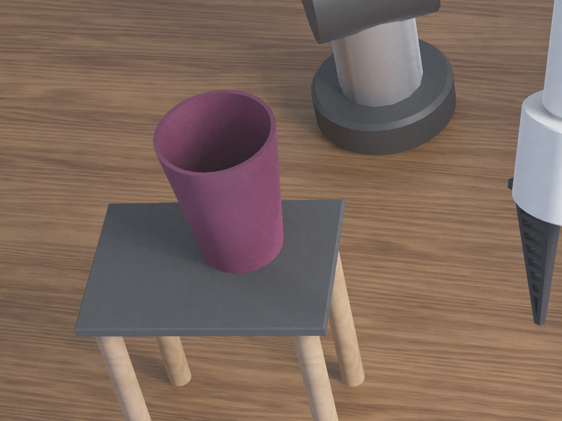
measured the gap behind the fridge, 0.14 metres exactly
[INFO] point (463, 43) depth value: 1.56 metres
